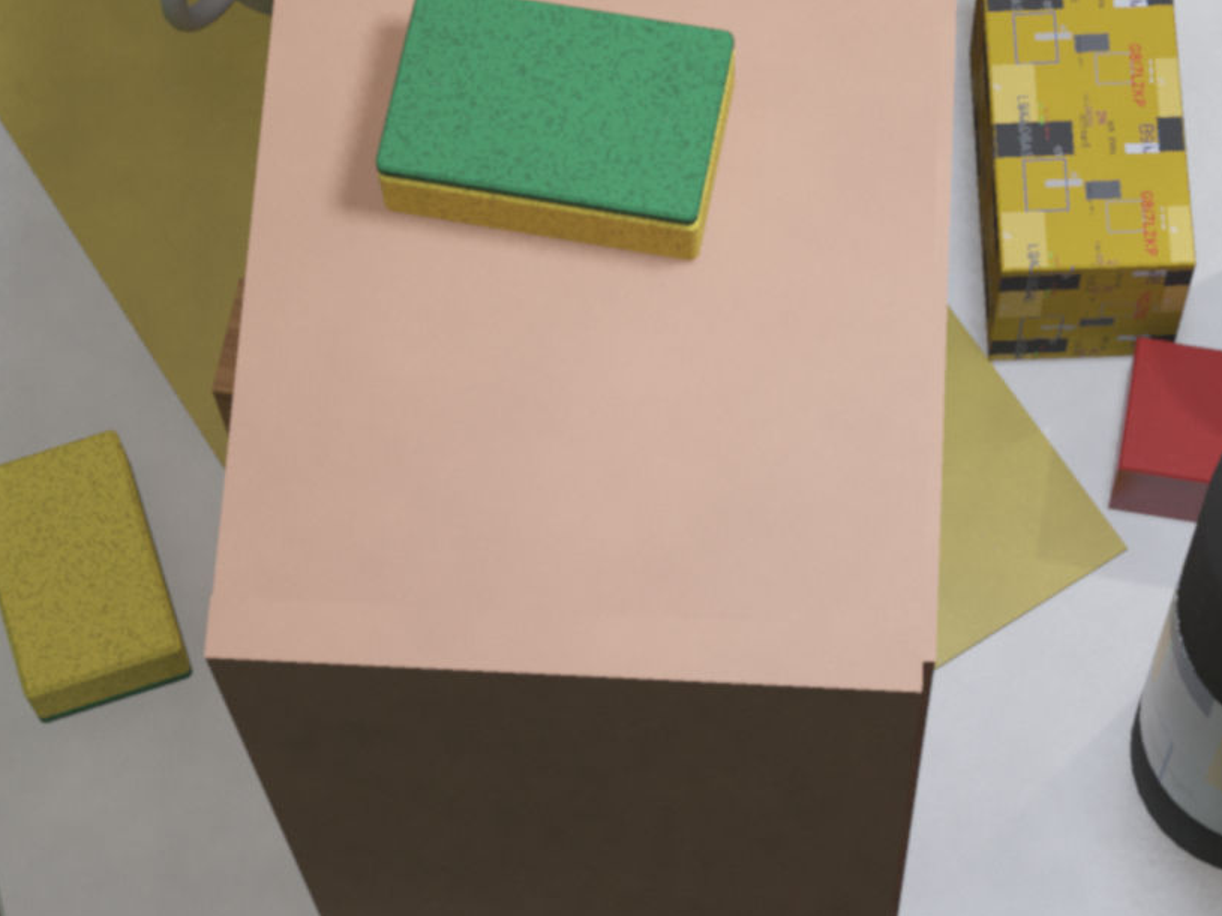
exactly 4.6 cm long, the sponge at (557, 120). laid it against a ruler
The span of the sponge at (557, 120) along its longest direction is 4.6 cm.
